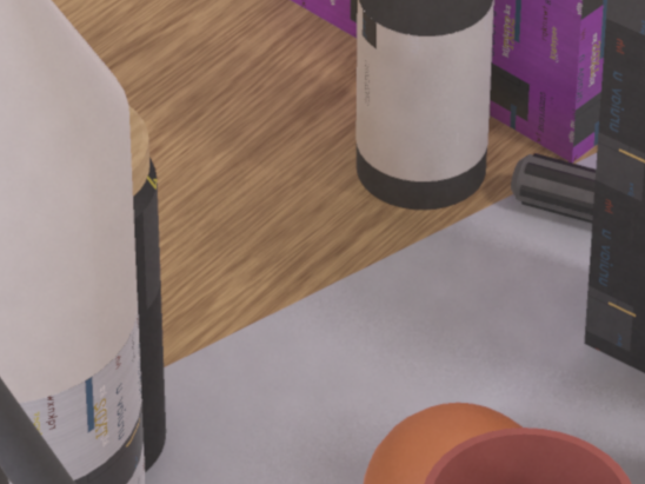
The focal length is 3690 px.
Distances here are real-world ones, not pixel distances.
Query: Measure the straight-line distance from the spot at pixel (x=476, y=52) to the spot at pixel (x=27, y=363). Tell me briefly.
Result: Straight line: 0.327m.
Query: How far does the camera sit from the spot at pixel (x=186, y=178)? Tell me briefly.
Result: 1.453m.
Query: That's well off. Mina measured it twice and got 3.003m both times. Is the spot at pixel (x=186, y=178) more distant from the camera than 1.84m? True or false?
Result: True.
